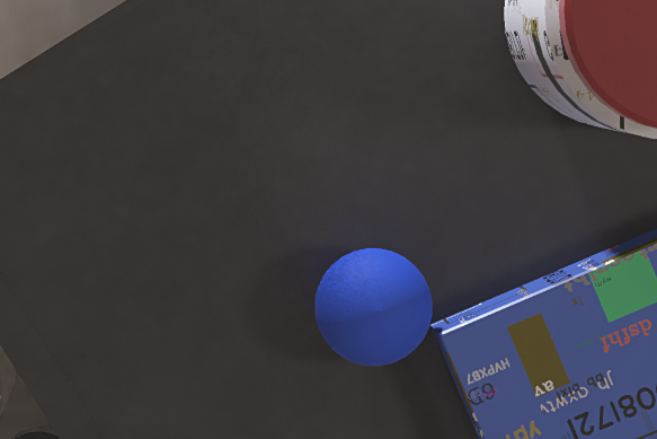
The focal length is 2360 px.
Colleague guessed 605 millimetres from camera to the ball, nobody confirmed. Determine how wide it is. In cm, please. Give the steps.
Depth: about 85.1 cm
Edge pixels: (314, 306), (432, 306)
Apparent size = 432 - 314 = 118 px
Actual size = depth * apparent size / focal length = 85.1 * 118 / 2360 = 4.3 cm
